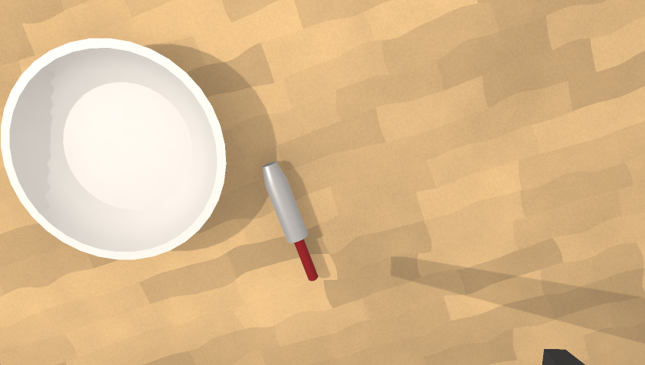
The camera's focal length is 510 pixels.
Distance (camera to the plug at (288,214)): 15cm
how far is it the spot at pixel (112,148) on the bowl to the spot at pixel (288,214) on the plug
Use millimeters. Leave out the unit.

55

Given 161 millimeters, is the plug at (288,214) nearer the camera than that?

Yes

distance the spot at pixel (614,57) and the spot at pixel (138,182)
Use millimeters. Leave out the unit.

140

